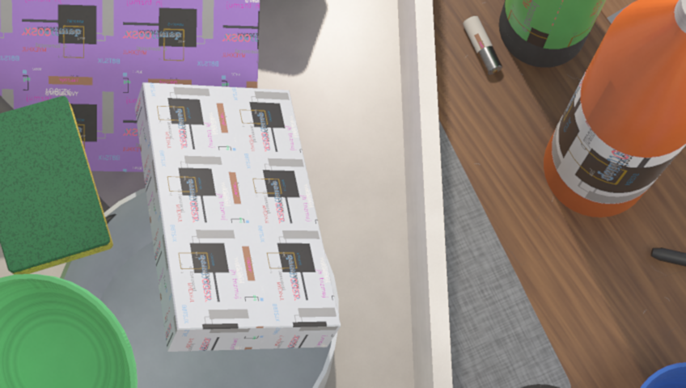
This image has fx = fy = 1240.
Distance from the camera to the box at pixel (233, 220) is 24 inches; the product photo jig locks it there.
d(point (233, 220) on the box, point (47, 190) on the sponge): 4 inches
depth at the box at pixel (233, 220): 24 inches
